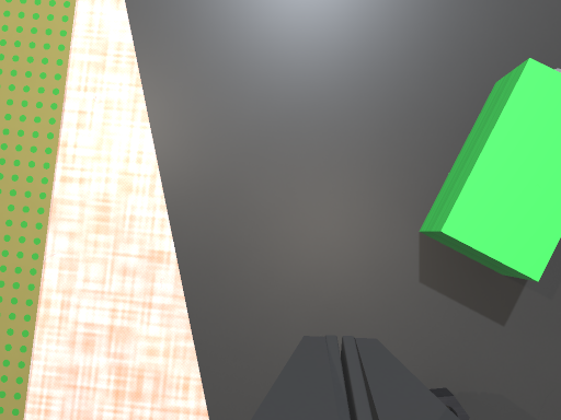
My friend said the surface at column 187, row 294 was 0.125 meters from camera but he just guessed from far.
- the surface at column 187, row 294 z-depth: 0.168 meters
